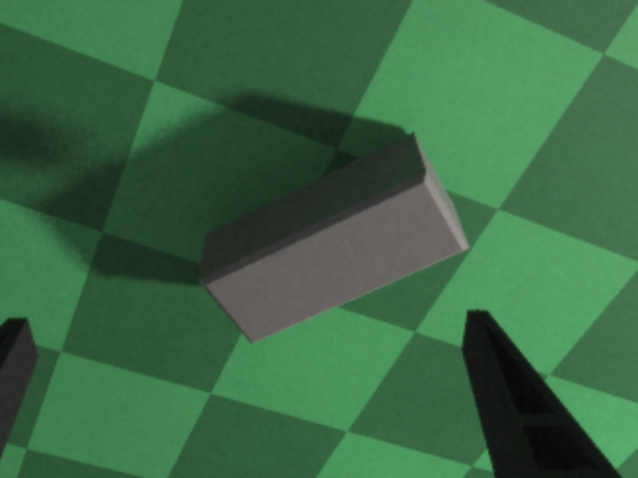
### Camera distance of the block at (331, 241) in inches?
about 6.3 inches

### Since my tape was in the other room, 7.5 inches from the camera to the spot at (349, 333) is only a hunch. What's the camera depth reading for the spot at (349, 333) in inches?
about 8.2 inches

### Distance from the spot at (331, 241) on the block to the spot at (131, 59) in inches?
about 2.4 inches

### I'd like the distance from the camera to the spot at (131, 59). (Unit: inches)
about 6.1 inches

